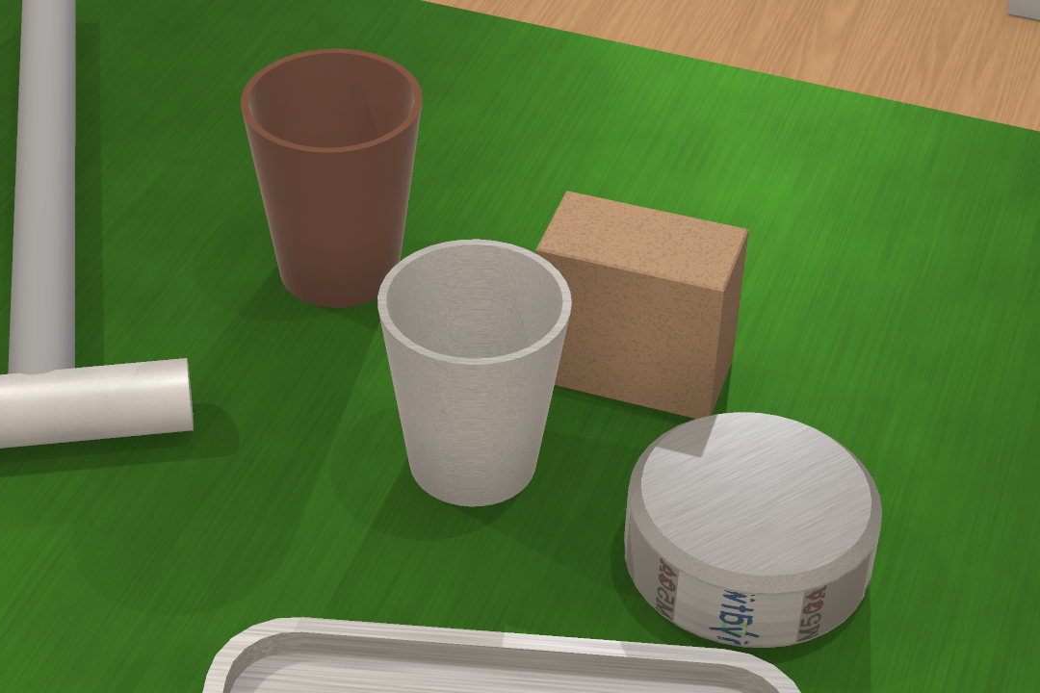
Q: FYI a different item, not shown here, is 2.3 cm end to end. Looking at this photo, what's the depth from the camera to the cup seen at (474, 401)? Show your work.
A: True span ≈ 9.3 cm
Opposite edges: (431, 495), (488, 240)
Apparent span = √((488 - 431)² + (495 - 240)²) = 261 px
Focal length ≈ 2050 px
Distance from the camera = focal length · true span / apparent span = 2050 · 9.3 / 261 = 73.0 cm
